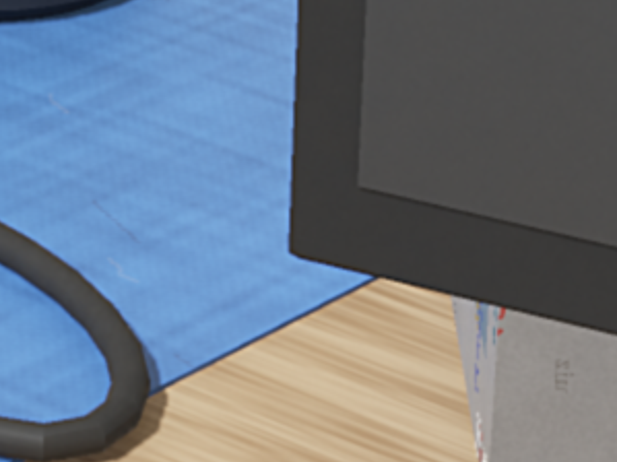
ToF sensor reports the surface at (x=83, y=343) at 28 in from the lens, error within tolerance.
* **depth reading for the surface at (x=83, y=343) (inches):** 28
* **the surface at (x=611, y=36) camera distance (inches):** 19.7
